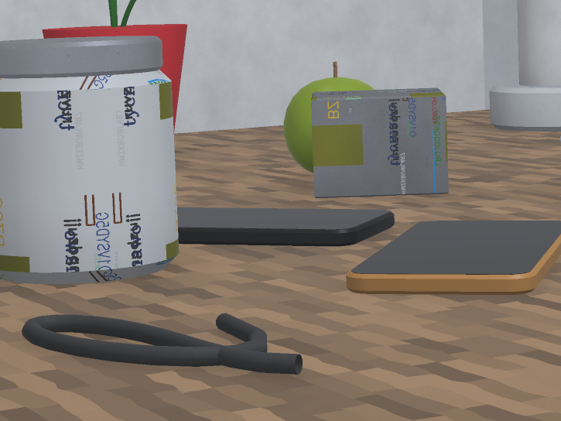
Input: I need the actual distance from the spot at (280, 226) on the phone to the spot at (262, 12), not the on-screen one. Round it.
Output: About 88 centimetres
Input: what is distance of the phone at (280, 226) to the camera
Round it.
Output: About 88 centimetres
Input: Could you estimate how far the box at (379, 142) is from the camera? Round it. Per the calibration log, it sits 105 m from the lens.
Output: That 105 m doesn't fit this picture. I'd estimate 105 centimetres.
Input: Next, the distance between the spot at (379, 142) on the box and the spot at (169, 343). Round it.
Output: About 44 centimetres
